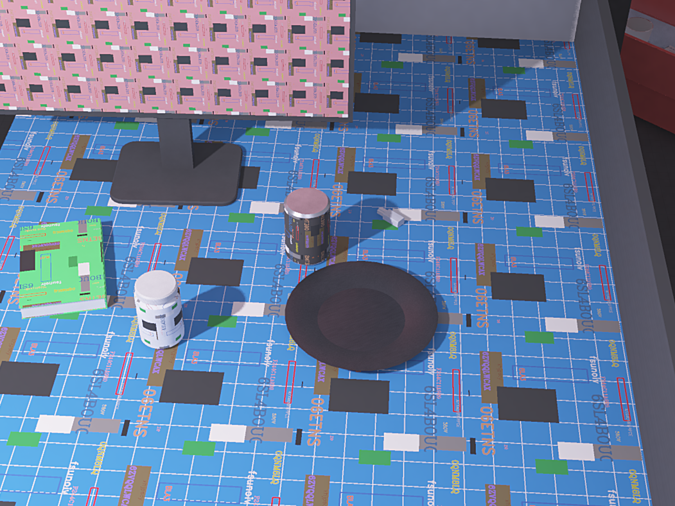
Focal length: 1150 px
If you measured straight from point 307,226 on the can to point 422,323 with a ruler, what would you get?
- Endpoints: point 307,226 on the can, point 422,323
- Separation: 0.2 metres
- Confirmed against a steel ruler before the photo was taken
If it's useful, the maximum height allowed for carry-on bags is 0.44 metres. 0.2 metres
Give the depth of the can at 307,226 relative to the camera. Depth: 1.51 metres.
